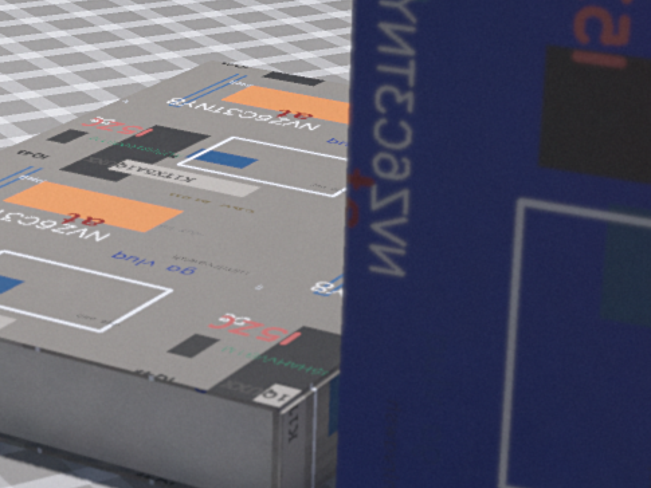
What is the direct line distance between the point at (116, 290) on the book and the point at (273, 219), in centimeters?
It's about 5.6 centimeters.
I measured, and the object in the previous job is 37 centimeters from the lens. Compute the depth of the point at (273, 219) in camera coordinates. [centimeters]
Somewhere near 49.7 centimeters.
